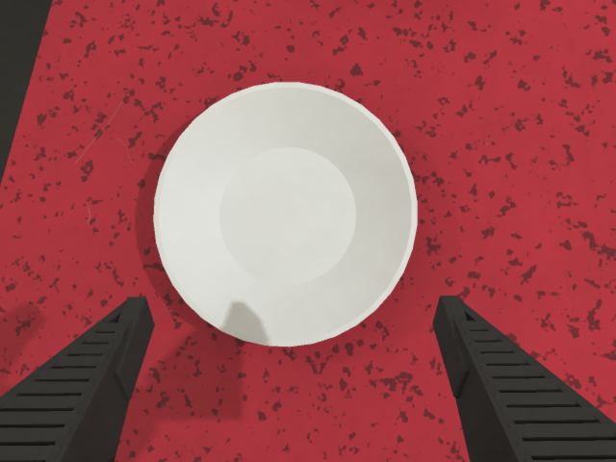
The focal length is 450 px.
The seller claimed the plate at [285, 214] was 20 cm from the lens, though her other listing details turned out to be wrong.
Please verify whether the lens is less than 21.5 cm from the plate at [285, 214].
no

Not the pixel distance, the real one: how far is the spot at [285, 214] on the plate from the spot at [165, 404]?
13.3 cm

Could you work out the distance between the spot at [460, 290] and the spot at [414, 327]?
3.4 cm

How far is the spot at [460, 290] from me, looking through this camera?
25.6 cm

